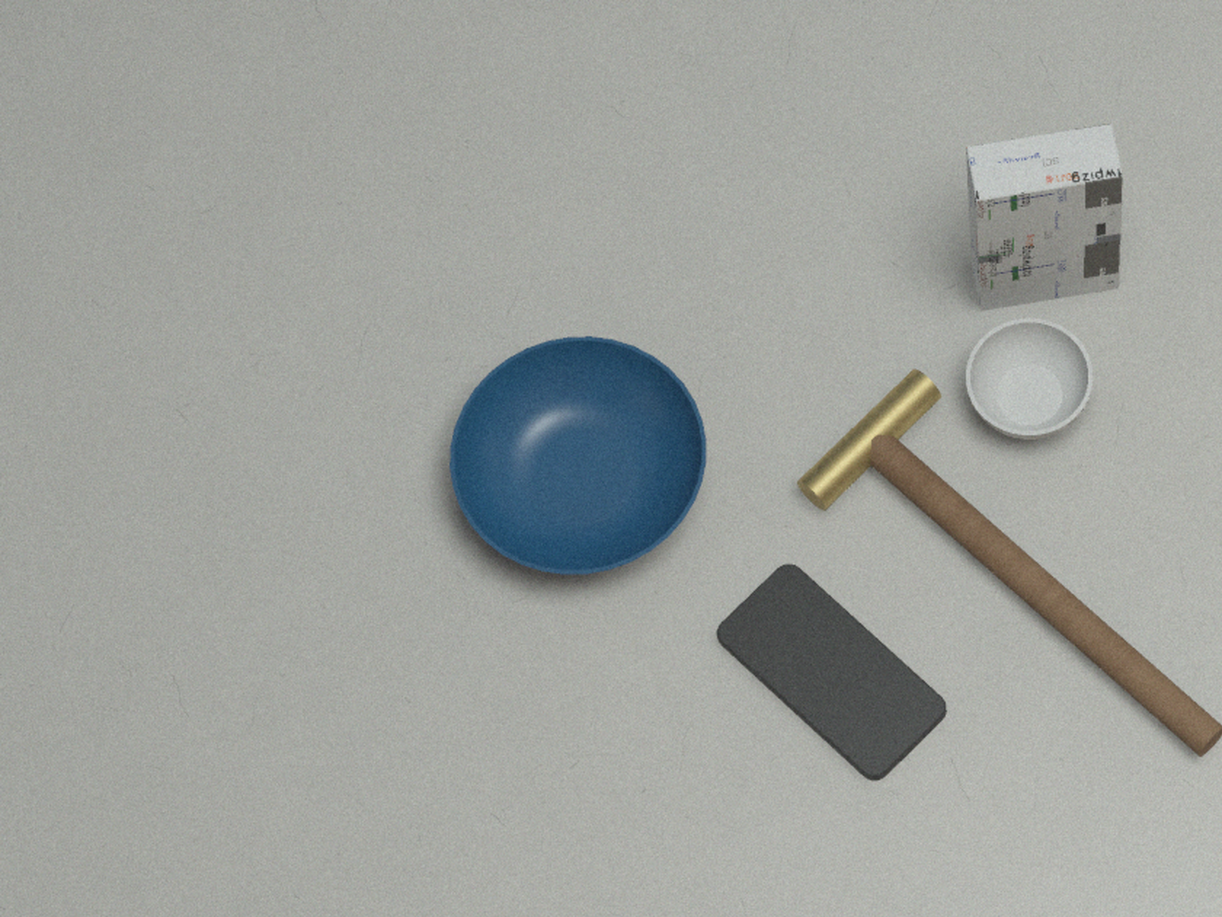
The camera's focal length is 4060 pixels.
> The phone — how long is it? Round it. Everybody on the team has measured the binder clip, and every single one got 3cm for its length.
Probably 15cm.
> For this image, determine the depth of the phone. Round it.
The camera is 264cm from the phone.
